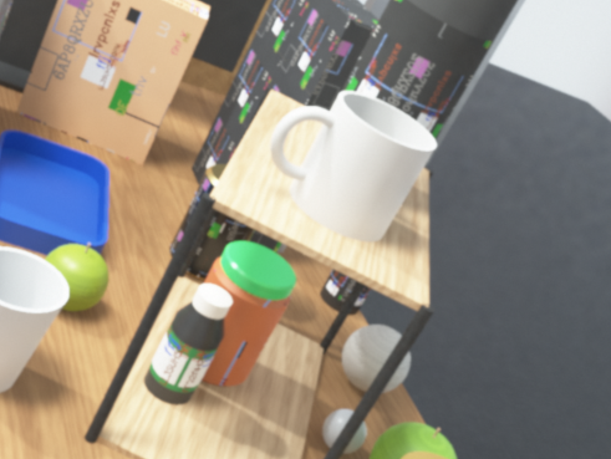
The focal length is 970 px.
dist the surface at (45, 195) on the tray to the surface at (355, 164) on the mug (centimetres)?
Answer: roughly 46.1 cm
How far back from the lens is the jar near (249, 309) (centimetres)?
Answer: roughly 83.7 cm
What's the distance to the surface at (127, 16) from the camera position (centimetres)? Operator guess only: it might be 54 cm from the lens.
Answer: roughly 112.2 cm
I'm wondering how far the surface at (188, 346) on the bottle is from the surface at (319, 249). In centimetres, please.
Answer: roughly 18.5 cm
